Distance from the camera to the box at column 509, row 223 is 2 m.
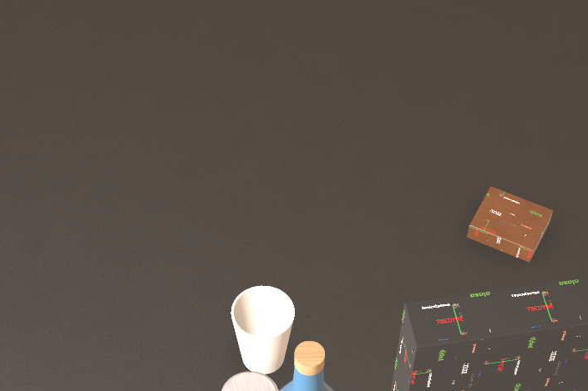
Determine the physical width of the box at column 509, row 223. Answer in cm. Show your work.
Depth ≈ 200.0 cm (given)
Edges: (478, 211), (541, 236)
Apparent size = √((541 - 478)² + (236 - 211)²) = 68 px
Focal length ≈ 1280 px
Physical size = depth · apparent size / focal length = 200.0 · 68 / 1280 = 10.6 cm
